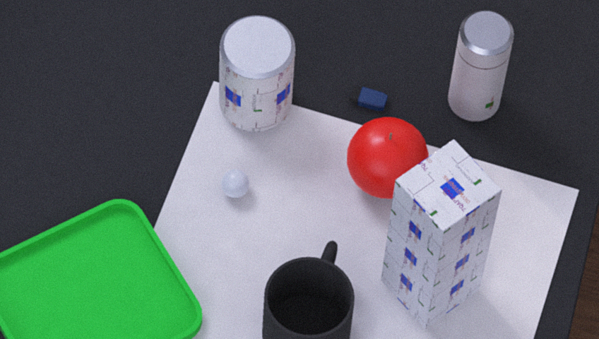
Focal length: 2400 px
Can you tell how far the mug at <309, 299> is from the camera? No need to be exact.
The depth is 8 feet.
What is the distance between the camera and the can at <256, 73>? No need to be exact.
I'd say 8 feet.
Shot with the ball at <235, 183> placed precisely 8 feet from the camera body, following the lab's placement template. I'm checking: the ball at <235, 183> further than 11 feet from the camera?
no
